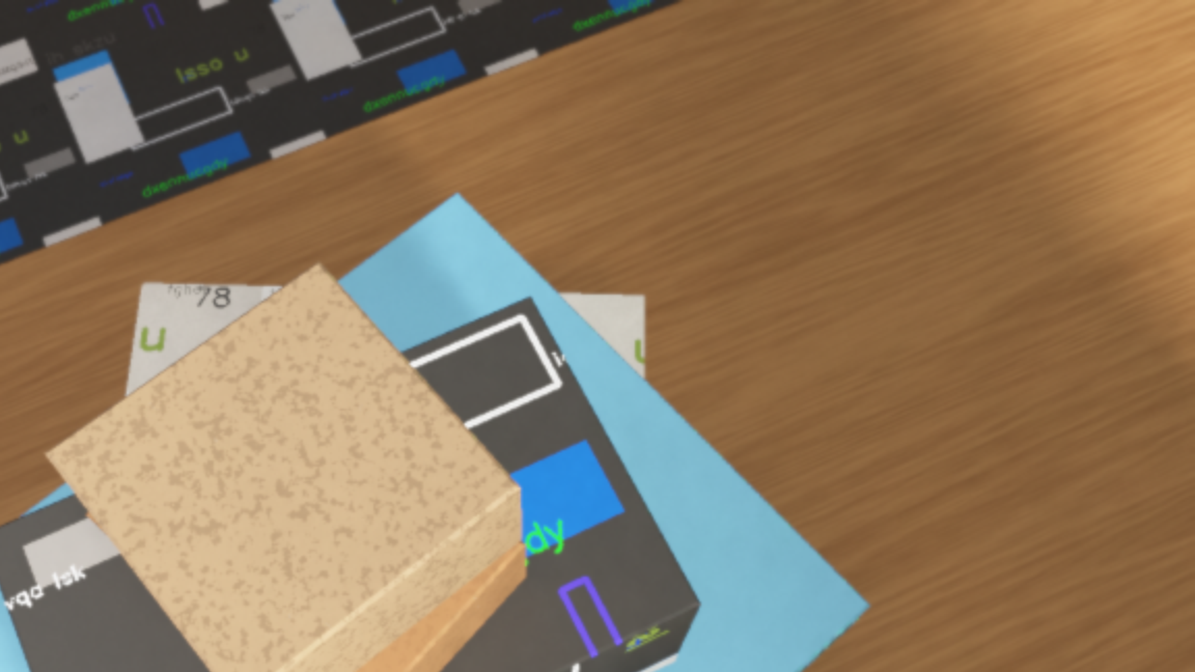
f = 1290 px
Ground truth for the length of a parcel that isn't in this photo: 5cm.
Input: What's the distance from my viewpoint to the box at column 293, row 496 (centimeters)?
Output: 23.3cm
